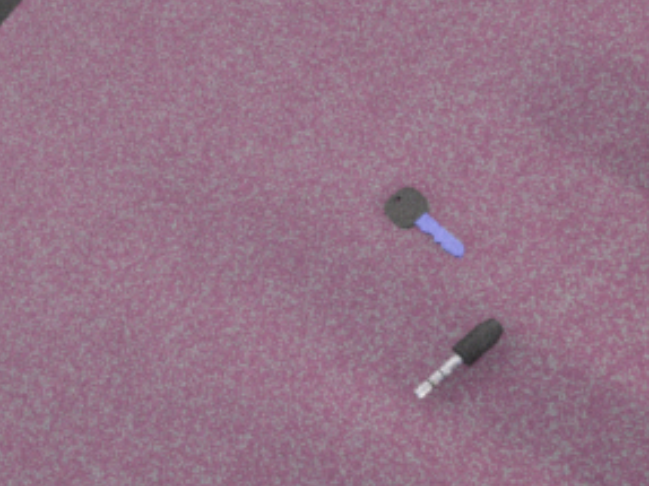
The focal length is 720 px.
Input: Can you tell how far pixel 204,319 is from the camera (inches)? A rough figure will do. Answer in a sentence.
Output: The range from the camera to pixel 204,319 is 16 inches.
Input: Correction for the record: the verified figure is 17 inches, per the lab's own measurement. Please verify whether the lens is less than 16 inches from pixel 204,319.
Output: No
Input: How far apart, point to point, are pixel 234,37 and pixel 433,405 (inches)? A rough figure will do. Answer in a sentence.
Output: A straight line from pixel 234,37 to pixel 433,405 would be 12 inches long.
